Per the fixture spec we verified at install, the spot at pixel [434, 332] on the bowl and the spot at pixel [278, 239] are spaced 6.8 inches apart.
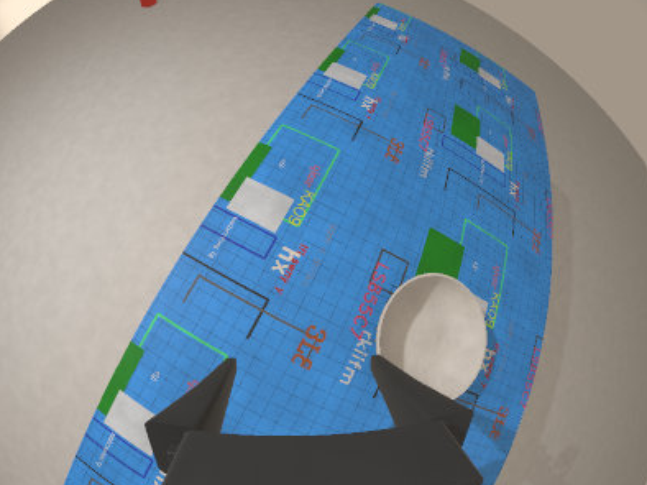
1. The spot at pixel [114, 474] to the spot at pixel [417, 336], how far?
Around 12.3 inches
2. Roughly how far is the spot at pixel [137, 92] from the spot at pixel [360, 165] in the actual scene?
Around 44.3 inches
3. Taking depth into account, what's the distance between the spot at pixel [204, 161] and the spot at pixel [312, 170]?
Around 27.4 inches
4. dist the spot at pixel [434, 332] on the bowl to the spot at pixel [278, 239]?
6.8 inches
